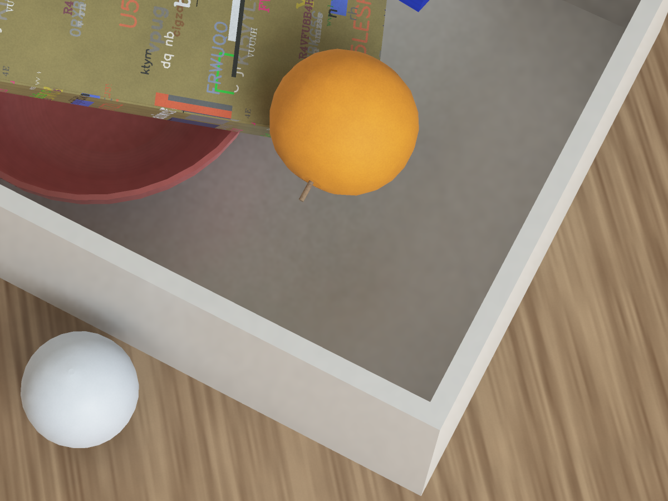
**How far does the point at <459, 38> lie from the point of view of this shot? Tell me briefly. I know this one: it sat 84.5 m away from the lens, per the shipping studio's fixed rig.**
I think there's been a mix-up: it looks like 84.5 cm, not 84.5 m.

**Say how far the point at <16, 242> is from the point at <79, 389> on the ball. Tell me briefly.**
It comes to 7.6 cm.

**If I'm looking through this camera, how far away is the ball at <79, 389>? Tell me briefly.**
Around 71 cm.

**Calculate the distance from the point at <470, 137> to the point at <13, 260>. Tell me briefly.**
That's roughly 25.3 cm.

